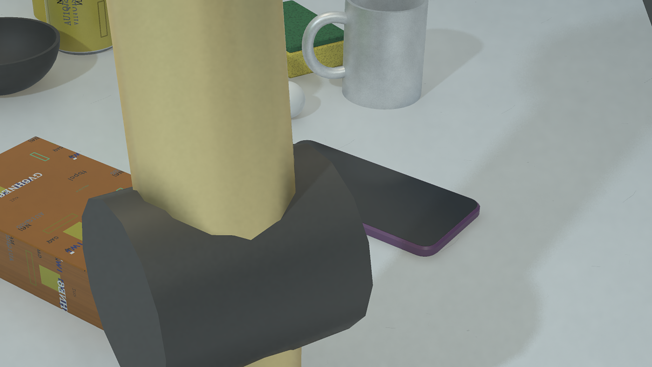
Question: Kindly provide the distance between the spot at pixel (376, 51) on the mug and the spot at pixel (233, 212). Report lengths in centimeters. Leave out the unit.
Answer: 46

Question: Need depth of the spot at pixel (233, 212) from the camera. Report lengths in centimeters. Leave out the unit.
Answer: 40

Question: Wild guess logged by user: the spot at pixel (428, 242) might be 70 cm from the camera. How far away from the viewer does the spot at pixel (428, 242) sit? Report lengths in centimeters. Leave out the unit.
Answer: 68

